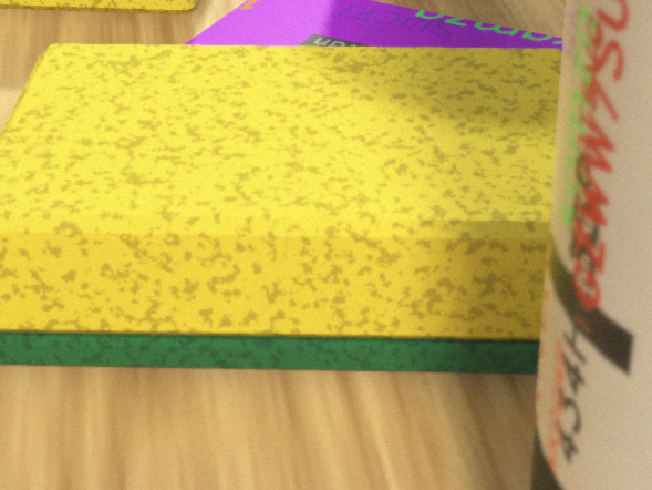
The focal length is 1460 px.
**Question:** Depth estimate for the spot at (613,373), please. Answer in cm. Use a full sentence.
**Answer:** Along the camera's viewing axis, the spot at (613,373) is 13.9 cm out.

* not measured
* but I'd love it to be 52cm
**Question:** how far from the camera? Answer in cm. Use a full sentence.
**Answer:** In camera coordinates, the spot at (613,373) has a depth of 13.9 cm.

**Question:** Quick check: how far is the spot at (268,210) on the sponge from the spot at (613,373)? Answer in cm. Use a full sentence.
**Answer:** Going straight from the spot at (268,210) on the sponge to the spot at (613,373) covers 9.5 cm.

